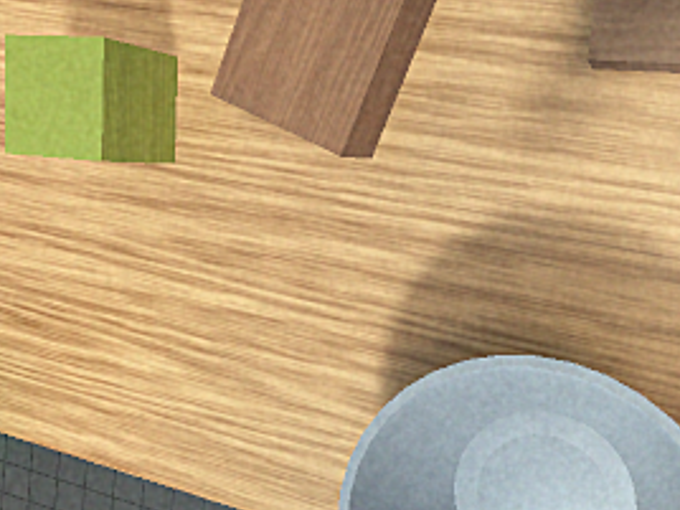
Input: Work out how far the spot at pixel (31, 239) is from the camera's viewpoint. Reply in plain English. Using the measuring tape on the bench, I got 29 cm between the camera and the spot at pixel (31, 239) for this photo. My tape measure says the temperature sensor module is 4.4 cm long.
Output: You said it's 29 cm.
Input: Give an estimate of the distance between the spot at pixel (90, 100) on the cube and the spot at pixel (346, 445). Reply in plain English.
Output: It comes to 13.4 cm.
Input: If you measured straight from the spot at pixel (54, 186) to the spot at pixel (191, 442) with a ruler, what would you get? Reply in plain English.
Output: Straight line: 10.6 cm.
